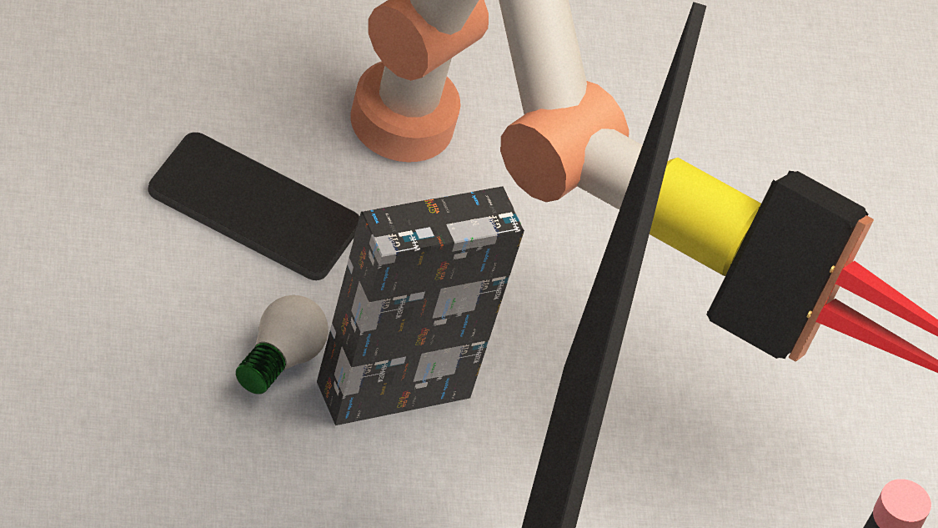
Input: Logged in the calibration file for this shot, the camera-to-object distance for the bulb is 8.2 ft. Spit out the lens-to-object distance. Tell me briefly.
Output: The range from the camera to the bulb is 8.2 ft.
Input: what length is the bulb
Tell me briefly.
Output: The overall length of the bulb works out to 0.3 ft.
